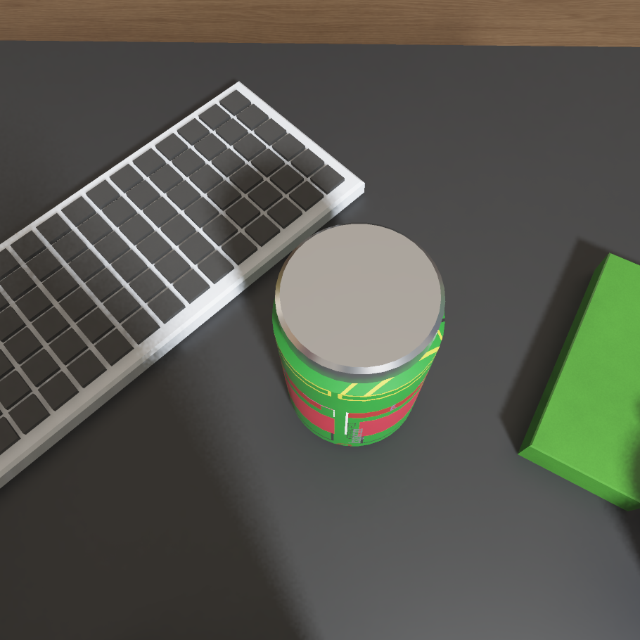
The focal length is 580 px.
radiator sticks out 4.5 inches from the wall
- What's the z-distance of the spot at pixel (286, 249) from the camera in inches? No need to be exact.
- 14 inches
